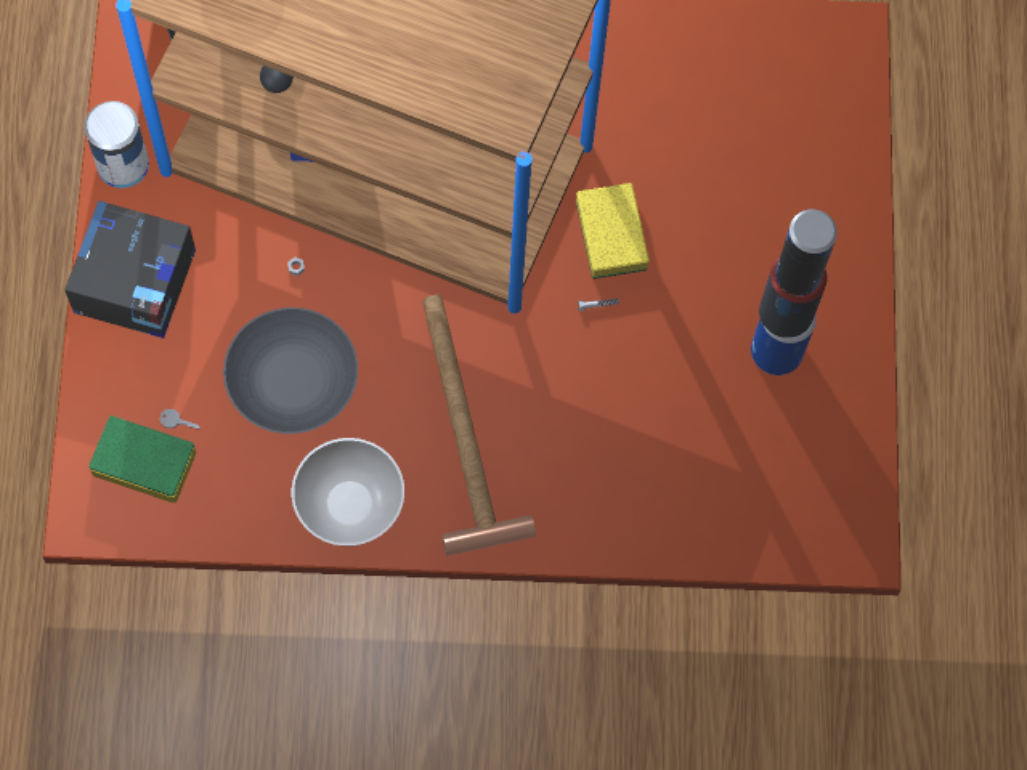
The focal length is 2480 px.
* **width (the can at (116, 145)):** 0.2 ft
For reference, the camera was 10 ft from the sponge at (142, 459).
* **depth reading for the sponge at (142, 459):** 10 ft
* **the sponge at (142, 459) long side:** 0.4 ft
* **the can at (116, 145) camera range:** 10.1 ft
